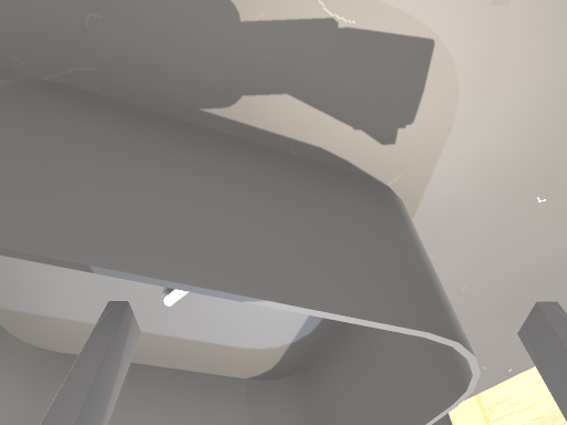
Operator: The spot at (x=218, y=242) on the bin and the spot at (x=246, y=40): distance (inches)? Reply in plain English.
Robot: Looks like 2.9 inches.
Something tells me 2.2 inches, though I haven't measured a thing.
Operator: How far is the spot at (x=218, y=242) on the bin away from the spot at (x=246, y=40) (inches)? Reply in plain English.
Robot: Roughly 2.9 inches in a straight line.
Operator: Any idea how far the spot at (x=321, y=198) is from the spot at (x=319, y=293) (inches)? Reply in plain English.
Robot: Approximately 1.8 inches.
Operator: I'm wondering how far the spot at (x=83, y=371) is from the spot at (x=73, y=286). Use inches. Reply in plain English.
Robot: Somewhere around 5.4 inches.
